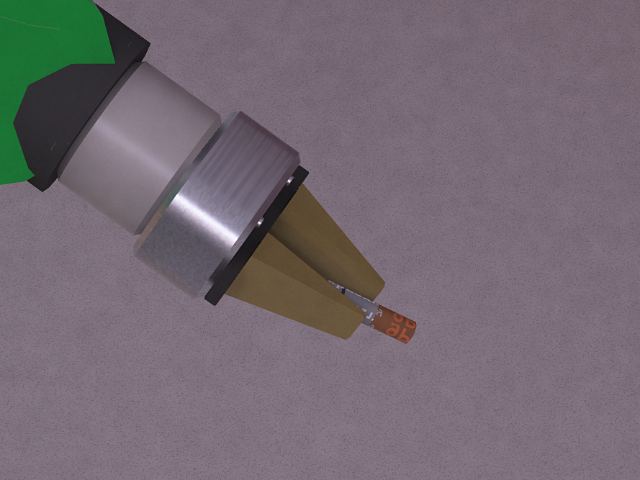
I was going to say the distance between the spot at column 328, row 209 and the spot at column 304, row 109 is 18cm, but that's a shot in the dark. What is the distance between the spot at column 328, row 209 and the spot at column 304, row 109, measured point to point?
23.8cm.
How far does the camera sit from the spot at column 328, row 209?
289cm.
